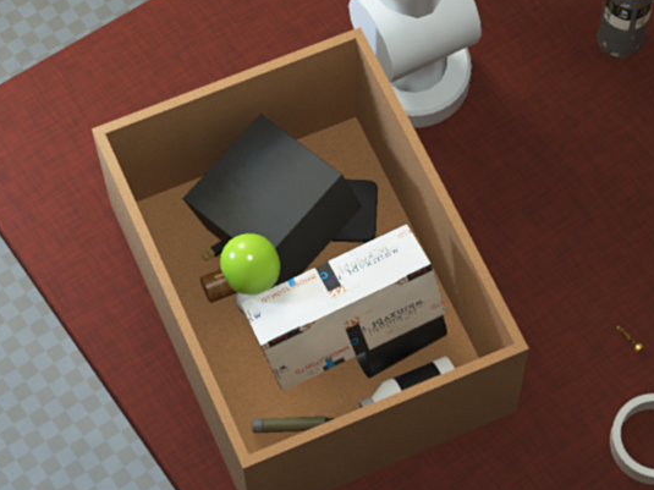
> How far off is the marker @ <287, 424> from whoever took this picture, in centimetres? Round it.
203
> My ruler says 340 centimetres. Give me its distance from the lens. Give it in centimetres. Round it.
340
